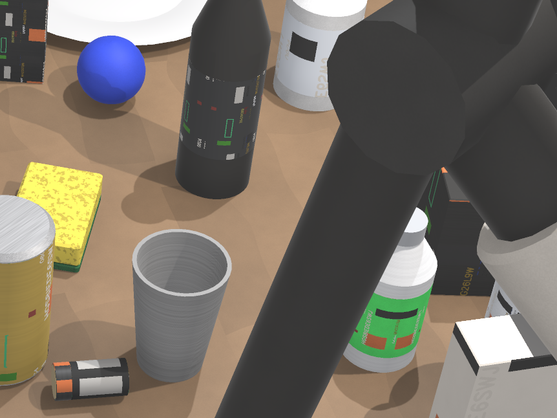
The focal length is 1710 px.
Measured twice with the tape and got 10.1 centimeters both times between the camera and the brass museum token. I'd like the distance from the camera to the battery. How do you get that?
Real size ≈ 2.5 cm
Opposite edges: (89, 360), (91, 398)
Size in pixels = √((91 - 89)² + (398 - 360)²) = 38 px
Distance = focal length × real size / size in pixels = 1710 × 2.5 / 38 = 112.5 cm
